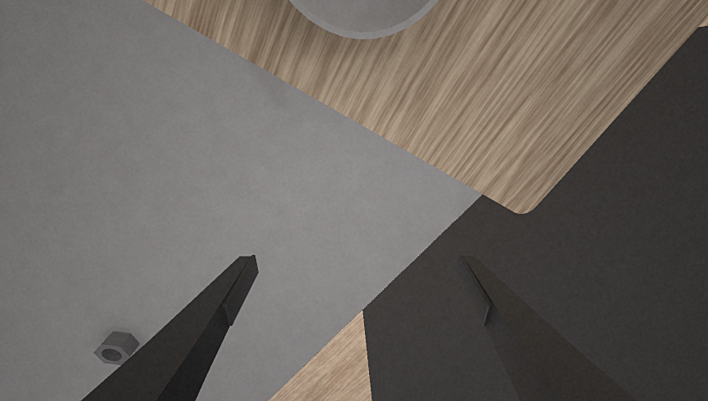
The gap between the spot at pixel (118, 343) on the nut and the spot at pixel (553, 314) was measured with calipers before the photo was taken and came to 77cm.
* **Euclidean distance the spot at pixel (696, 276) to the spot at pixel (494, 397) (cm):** 42.8
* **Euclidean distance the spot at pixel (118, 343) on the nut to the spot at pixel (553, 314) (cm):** 77
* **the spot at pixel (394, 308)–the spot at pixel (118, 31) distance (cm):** 103.6
